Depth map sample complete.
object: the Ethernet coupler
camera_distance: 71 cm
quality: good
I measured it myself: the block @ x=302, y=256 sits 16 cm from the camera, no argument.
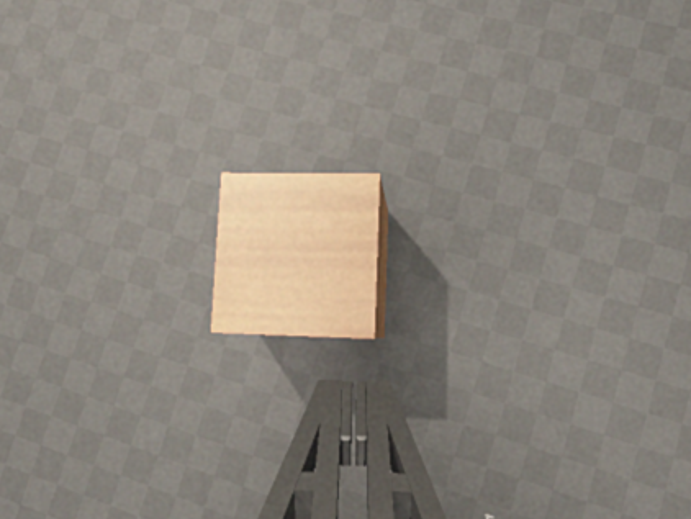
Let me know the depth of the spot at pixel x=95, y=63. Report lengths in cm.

about 23 cm

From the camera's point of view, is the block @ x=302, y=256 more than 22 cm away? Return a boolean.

false

